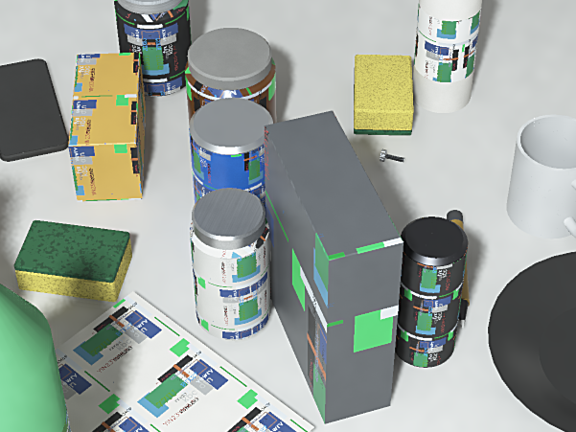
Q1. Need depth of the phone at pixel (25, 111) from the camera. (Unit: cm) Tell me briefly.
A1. That's 136.6 centimetres.

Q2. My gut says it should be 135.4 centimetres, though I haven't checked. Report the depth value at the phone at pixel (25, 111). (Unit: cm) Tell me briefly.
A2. I'd estimate 136.6 centimetres.

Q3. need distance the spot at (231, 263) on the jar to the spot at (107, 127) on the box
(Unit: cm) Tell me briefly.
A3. It comes to 23.1 centimetres.

